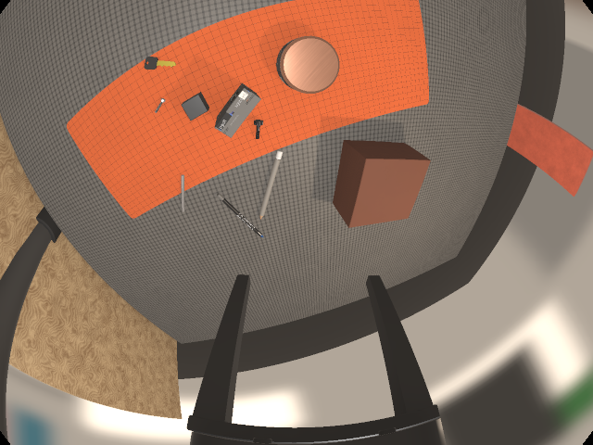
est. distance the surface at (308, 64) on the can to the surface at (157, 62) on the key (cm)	20.8
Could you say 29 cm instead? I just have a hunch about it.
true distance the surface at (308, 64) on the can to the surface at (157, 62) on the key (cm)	20.8
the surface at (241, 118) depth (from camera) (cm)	24.6
